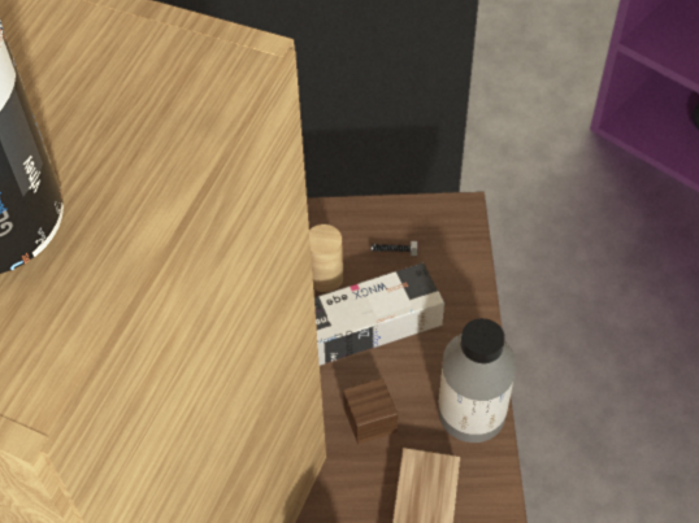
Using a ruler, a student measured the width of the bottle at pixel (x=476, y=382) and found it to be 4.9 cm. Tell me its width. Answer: 4.9 cm
